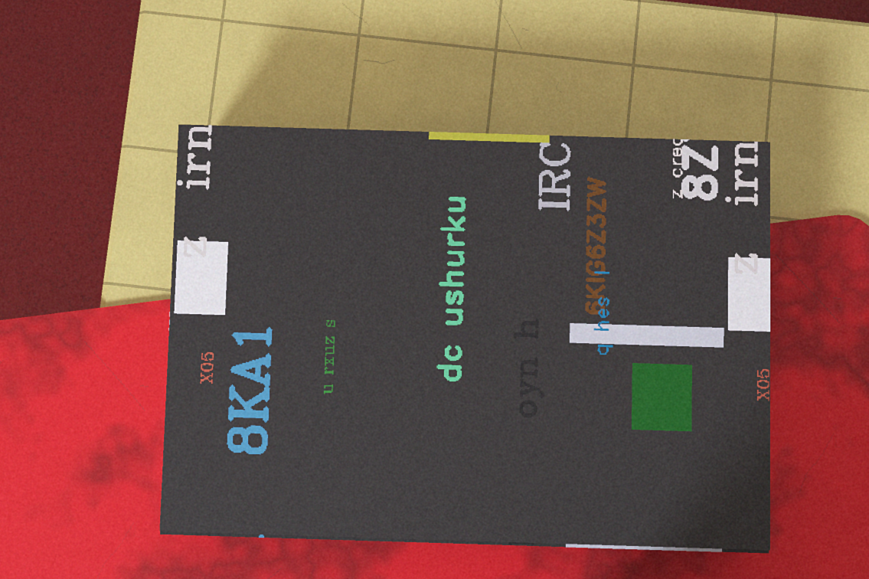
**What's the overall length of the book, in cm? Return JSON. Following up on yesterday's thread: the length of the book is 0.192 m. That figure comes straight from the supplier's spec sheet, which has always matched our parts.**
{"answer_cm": 19.2}

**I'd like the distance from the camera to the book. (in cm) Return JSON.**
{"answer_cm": 42.6}

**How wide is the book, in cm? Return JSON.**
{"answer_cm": 13.1}

